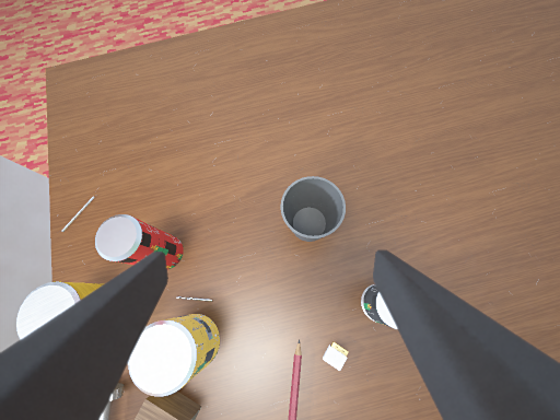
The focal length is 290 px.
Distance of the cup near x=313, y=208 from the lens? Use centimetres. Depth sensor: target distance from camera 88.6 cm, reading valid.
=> 88.6cm
